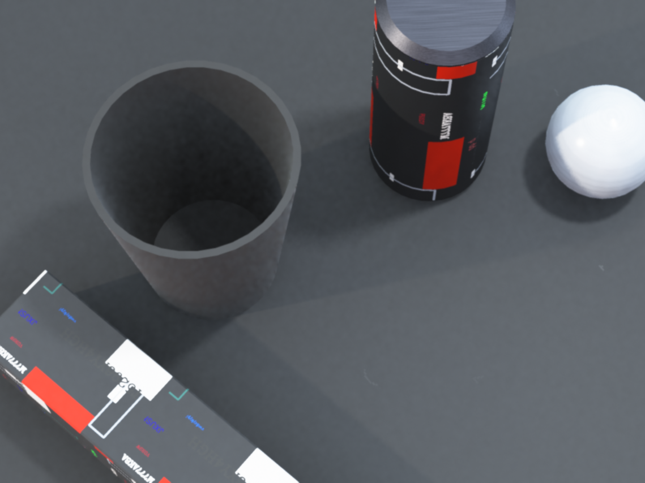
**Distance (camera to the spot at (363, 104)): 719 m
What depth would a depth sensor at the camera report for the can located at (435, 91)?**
599 mm

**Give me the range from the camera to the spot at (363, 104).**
That 719 m doesn't fit this picture. I'd estimate 719 mm.

